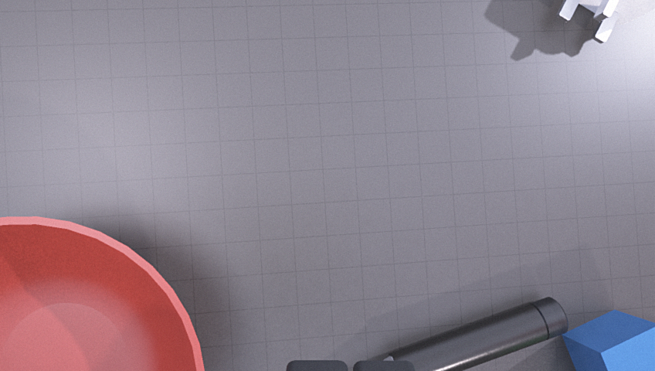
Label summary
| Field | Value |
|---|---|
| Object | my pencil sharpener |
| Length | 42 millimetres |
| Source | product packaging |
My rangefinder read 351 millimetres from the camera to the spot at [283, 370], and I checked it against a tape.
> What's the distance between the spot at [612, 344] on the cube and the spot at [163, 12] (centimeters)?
37.2
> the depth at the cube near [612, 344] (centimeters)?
33.2
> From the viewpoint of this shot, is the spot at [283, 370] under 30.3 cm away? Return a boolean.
False
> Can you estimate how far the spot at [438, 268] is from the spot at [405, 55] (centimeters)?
15.5
